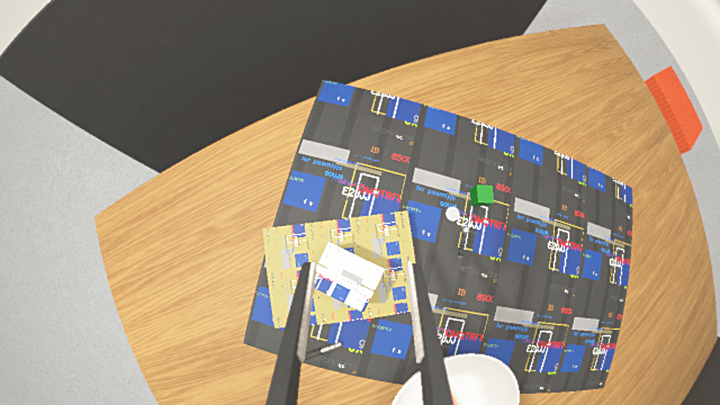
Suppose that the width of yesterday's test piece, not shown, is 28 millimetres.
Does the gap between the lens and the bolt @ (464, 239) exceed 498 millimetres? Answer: no
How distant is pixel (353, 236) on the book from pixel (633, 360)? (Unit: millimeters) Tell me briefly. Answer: Approximately 664 millimetres.
